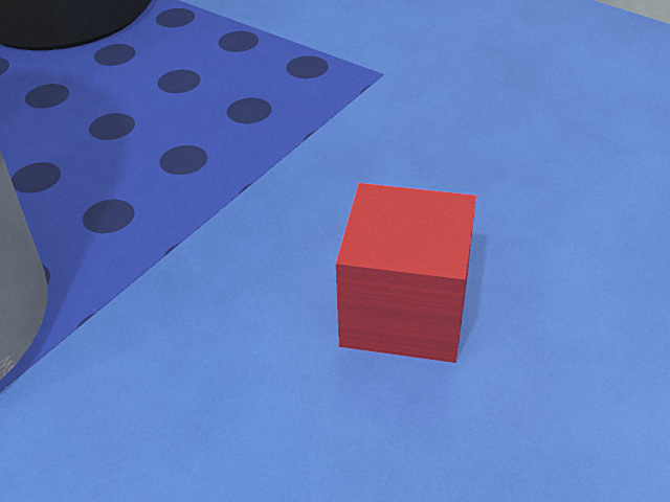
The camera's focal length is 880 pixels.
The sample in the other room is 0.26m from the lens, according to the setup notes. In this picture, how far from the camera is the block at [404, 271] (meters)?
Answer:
0.21m
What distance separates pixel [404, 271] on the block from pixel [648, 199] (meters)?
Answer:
0.11m
